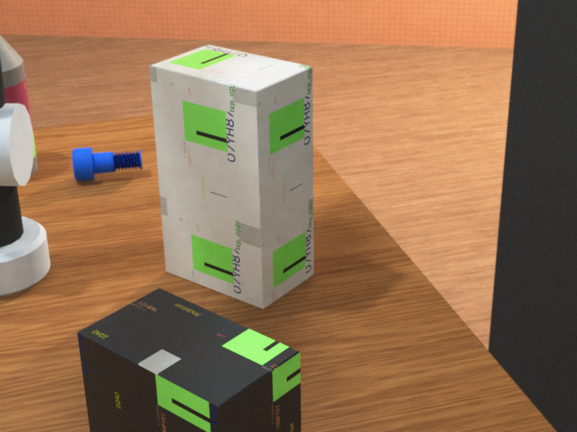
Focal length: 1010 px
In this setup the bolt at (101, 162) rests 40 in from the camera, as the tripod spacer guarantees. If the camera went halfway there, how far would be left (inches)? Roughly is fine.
20 in
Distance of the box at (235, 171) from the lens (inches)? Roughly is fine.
30 in
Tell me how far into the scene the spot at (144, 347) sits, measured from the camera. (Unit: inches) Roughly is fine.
24 in
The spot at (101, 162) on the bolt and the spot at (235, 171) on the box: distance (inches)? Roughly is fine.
12 in
